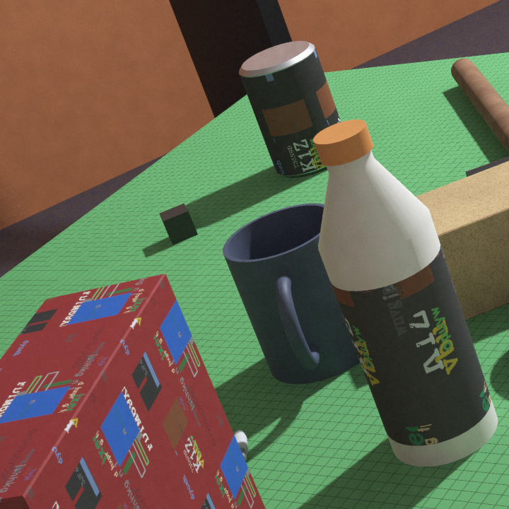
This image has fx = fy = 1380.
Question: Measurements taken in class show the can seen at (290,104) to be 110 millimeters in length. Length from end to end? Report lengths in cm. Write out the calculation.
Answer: Actual span ≈ 11.0 cm (from the question)
Answer: 11.0 cm
